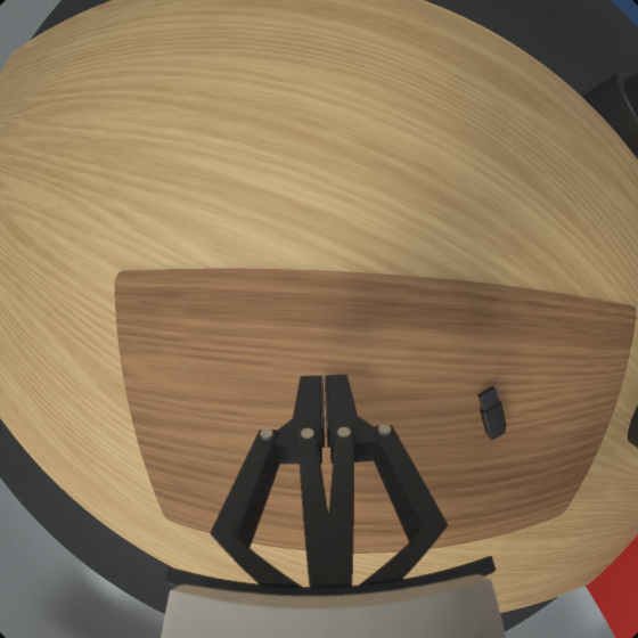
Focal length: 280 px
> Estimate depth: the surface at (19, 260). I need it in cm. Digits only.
16
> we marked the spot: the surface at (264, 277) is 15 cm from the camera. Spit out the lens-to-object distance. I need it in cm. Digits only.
15
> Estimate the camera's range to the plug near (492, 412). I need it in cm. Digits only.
15
